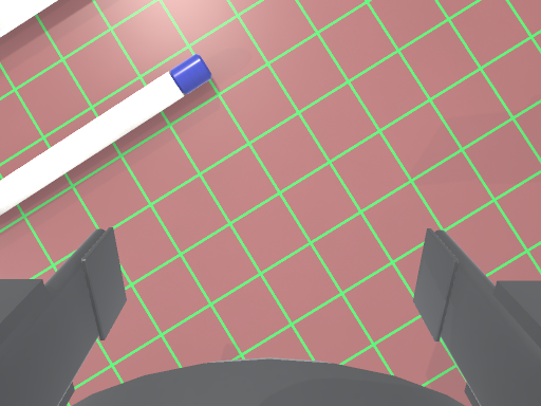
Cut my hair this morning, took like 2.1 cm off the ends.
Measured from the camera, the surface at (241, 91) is 15.3 cm away.
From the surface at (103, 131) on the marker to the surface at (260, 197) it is 6.7 cm.
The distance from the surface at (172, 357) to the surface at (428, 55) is 16.2 cm.
